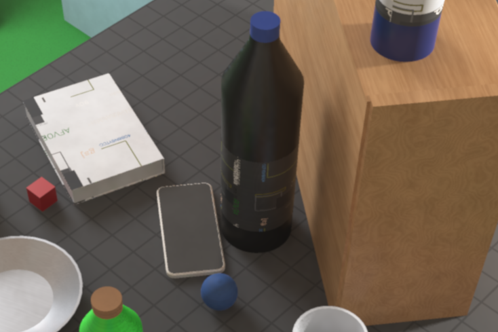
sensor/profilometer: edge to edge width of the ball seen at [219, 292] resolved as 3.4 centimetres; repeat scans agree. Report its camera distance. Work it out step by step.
Actual span = 3.4 cm (as stated)
Edges: (201, 291), (237, 291)
Span in the image = 237 - 201 = 36 px
Focal length ≈ 990 px
Distance = focal length × actual span / span in the image = 990 × 3.4 / 36 = 93.5 cm
